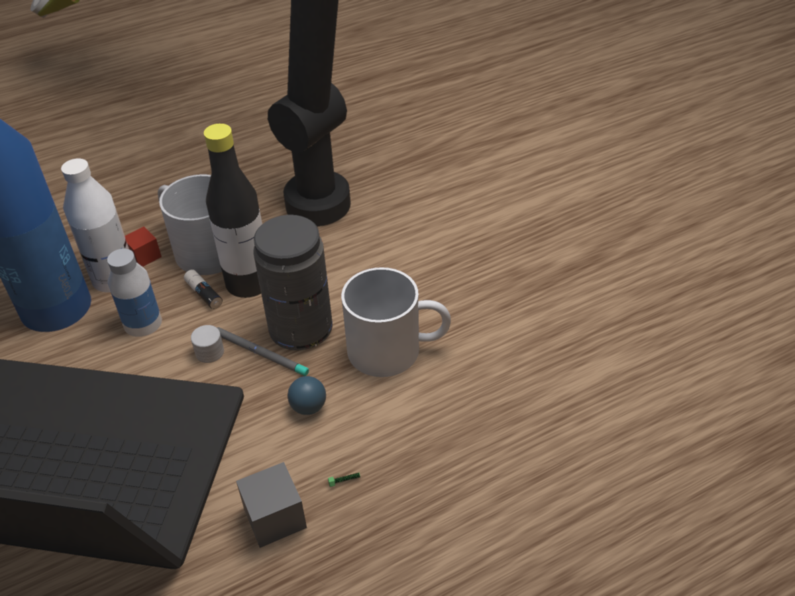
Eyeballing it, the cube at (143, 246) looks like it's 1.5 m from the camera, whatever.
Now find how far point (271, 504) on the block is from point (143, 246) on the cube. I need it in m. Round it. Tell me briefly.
approx 0.45 m

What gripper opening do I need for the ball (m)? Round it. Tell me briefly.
It's about 0.04 m across.

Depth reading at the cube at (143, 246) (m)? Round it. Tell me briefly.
The cube at (143, 246) sits about 1.15 m away.

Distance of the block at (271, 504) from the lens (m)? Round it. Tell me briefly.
Maybe 0.85 m.

